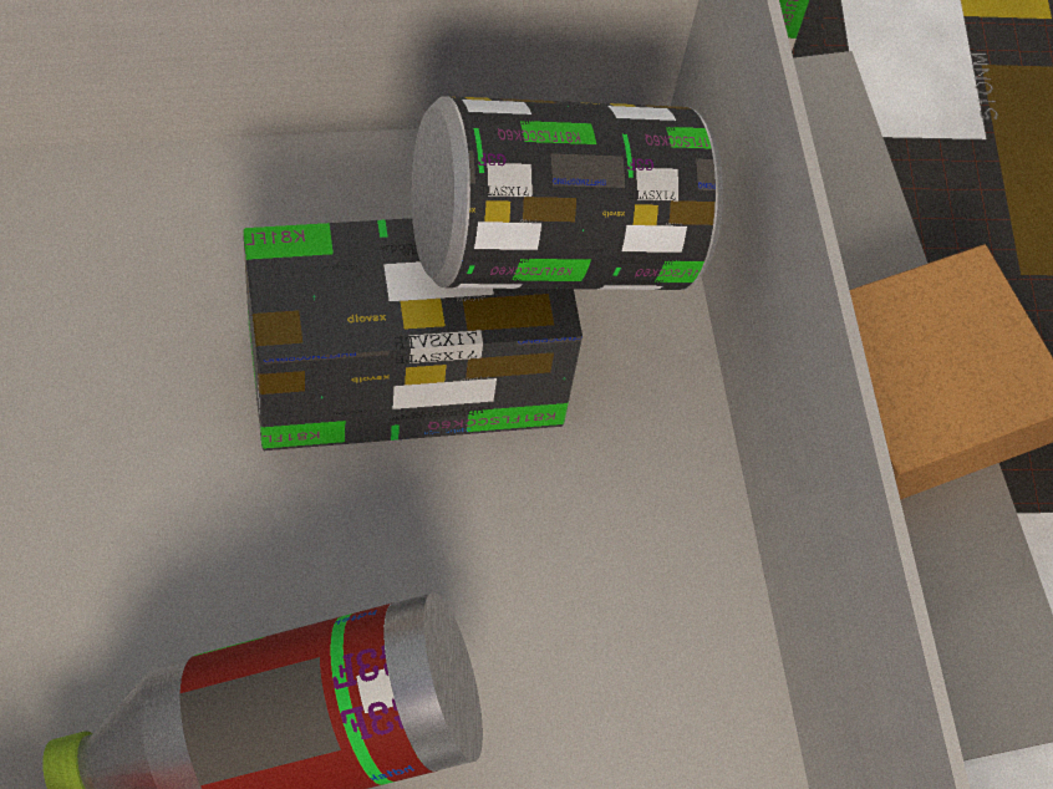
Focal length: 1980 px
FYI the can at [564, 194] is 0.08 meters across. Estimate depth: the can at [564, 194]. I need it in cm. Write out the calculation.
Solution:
Real size = 8.0 cm (given)
Edges: (564, 287), (570, 102)
Size in pixels = sqrt((570 - 564)^2 + (287 - 102)^2) = 185 px
Depth = focal length * real size / size in pixels = 1980 * 8.0 / 185 = 85.6 cm
